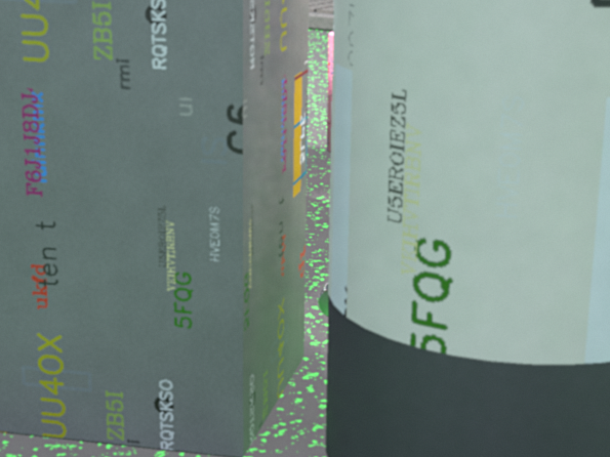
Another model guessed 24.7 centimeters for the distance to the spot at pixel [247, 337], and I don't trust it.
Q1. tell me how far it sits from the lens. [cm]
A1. 28.2 centimetres from the camera.

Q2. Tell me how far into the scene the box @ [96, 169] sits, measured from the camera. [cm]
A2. I'd say 27.5 centimetres.

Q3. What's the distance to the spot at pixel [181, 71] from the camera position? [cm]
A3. It's about 26.4 centimetres away.

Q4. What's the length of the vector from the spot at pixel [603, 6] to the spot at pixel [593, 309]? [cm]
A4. Roughly 6 centimetres.

